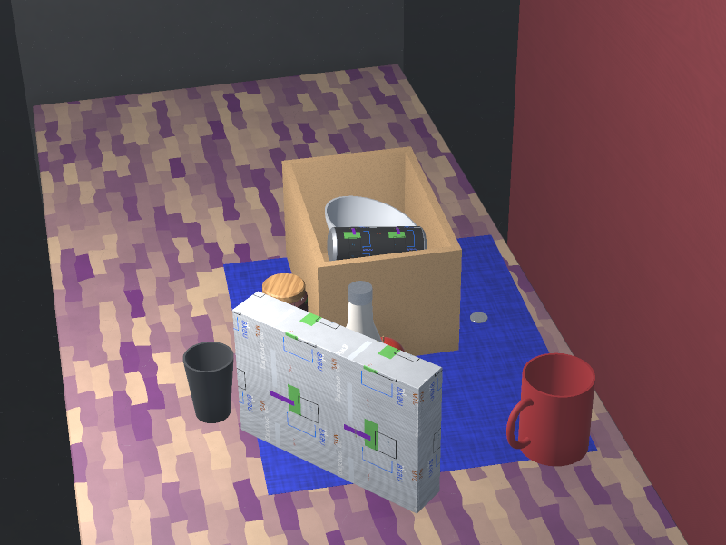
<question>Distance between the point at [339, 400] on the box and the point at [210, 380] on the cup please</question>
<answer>around 0.21 m</answer>
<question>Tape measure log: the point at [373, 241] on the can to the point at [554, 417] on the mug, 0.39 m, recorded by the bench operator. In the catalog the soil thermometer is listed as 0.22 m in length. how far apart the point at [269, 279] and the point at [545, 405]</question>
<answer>around 0.46 m</answer>
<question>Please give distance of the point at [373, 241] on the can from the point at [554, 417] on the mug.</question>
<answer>0.39 m</answer>
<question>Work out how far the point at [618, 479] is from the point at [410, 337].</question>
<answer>around 0.38 m</answer>
